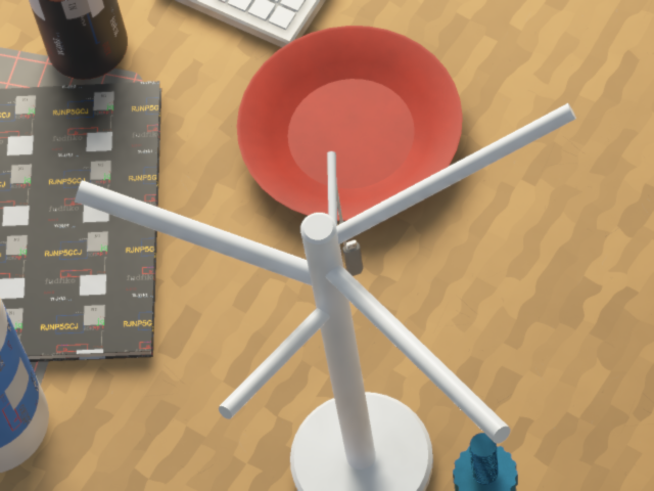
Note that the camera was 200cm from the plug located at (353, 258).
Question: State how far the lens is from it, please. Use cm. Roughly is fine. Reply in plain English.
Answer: The depth is 200cm.

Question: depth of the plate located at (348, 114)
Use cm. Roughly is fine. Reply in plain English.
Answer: It's 223cm away.

